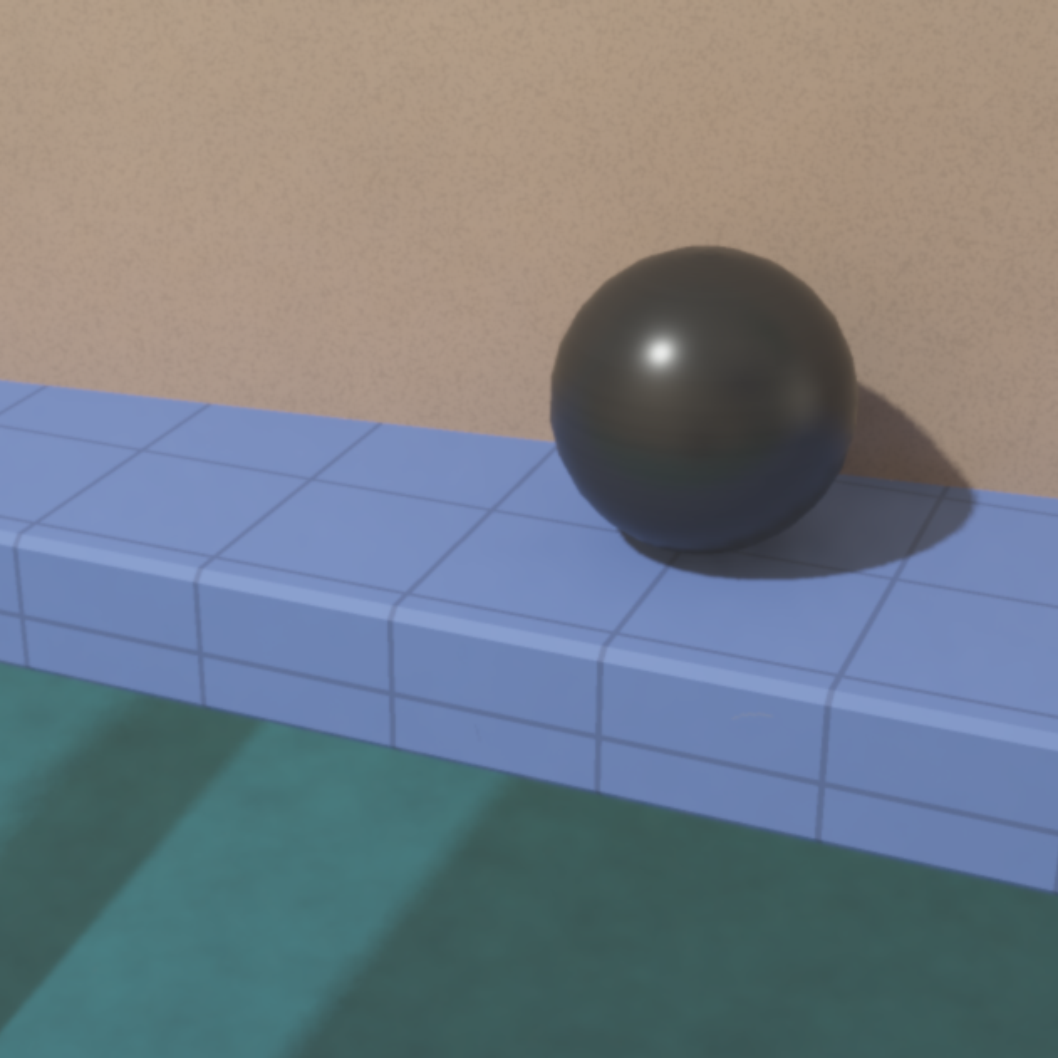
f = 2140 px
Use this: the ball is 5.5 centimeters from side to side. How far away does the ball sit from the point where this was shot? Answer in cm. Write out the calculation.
True size: about 5.5 cm (given)
Edges: (550, 399), (857, 399)
Apparent size = 857 - 550 = 307 px
Depth = focal length * true size / apparent size = 2140 * 5.5 / 307 = 38.3 cm
